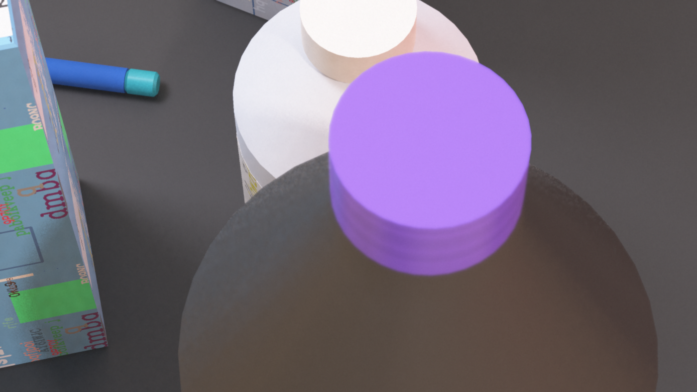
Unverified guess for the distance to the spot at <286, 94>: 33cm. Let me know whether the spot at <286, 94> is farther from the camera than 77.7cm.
no
